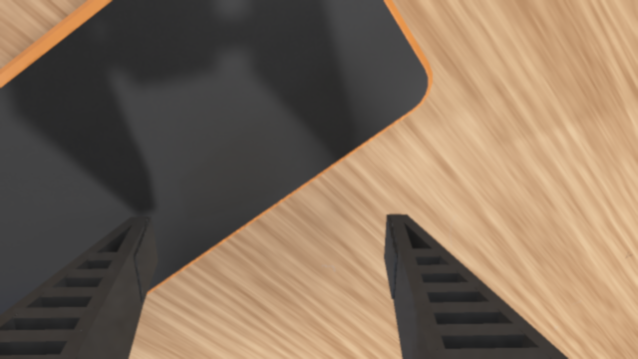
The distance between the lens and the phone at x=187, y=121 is 16.9 cm.
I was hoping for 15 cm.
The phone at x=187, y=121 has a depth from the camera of 16.9 cm.
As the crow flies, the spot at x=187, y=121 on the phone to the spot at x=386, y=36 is 5.7 cm.
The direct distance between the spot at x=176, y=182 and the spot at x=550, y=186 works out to 13.1 cm.
